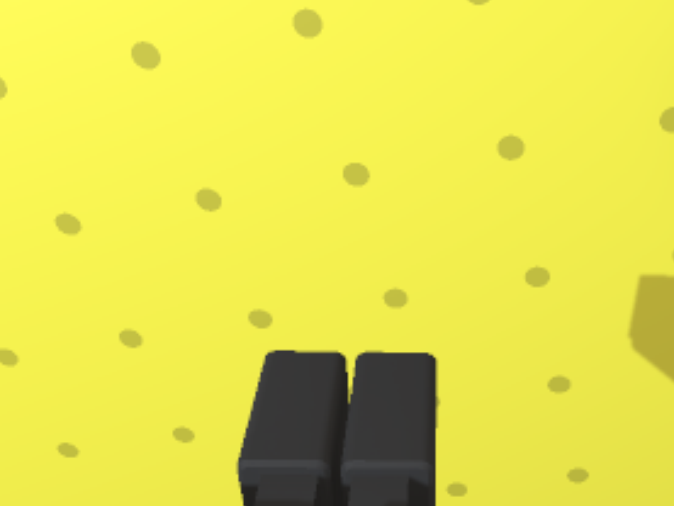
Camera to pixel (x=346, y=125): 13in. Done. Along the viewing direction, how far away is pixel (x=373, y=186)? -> 13.5in
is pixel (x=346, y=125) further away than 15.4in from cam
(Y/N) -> N
